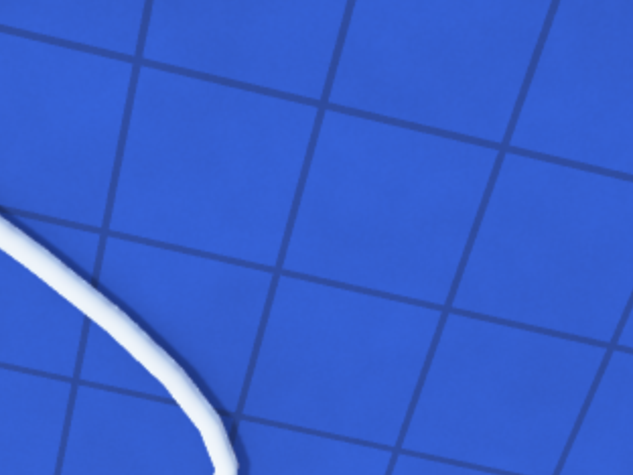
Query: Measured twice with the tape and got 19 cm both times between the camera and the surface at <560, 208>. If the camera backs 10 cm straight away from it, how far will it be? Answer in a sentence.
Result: That comes to 29 cm.
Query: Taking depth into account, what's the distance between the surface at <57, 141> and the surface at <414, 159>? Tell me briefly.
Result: 6.1 cm
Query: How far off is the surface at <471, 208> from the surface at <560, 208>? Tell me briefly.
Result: 1.5 cm
